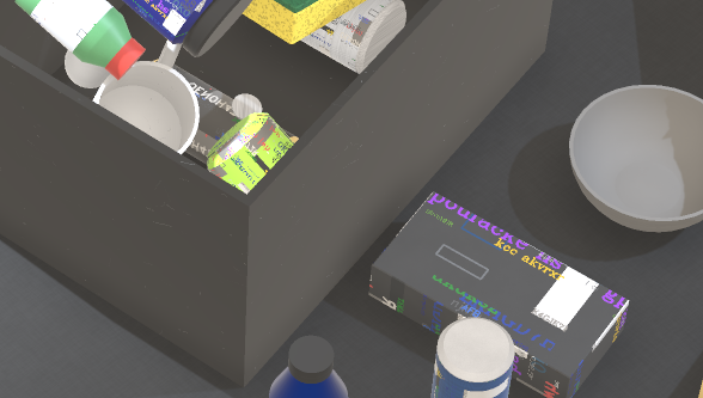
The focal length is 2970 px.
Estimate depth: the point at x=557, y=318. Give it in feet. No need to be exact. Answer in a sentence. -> The camera is separated from the point at x=557, y=318 by 7 feet.
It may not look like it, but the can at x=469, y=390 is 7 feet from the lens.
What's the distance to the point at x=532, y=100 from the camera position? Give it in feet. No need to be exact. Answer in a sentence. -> The distance from the camera to the point at x=532, y=100 is 8 feet.
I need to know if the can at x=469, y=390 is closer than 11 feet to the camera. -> Yes.
